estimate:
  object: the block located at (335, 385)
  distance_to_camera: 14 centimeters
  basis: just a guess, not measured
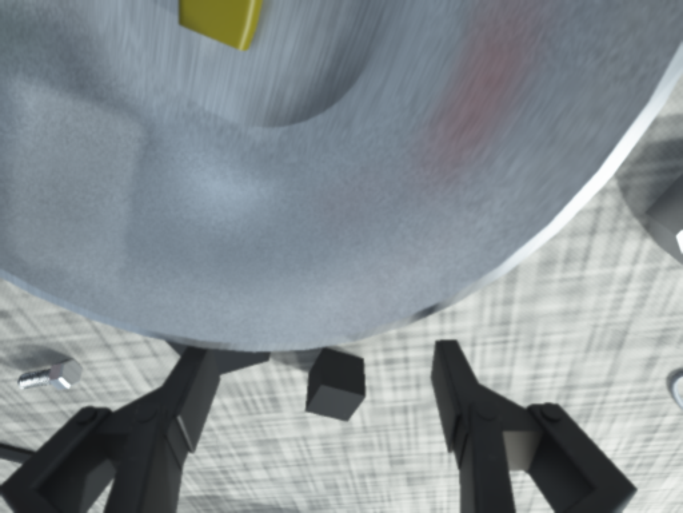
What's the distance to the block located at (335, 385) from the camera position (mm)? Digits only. 170
